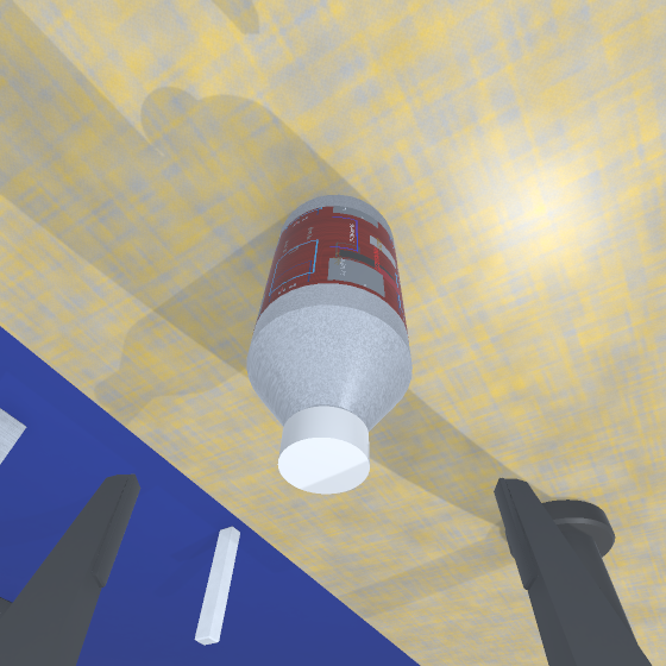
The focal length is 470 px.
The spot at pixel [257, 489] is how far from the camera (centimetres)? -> 41.9
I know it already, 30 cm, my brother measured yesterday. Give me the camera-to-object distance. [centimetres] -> 30
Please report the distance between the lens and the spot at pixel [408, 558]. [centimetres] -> 34.7
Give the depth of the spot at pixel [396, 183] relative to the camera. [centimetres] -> 17.7
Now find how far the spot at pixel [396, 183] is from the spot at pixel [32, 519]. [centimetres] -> 147.5
